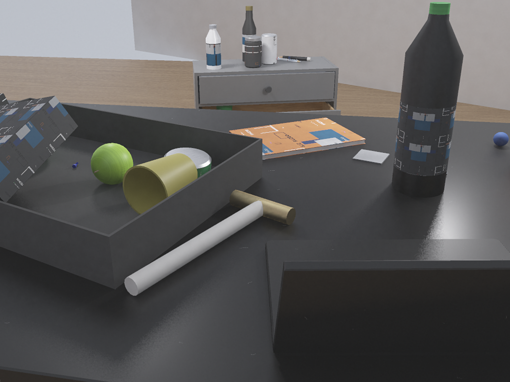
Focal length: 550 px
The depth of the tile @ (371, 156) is 1086 mm.
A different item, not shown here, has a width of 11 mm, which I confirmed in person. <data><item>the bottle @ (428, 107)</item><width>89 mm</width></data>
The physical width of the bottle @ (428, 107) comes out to 89 mm.
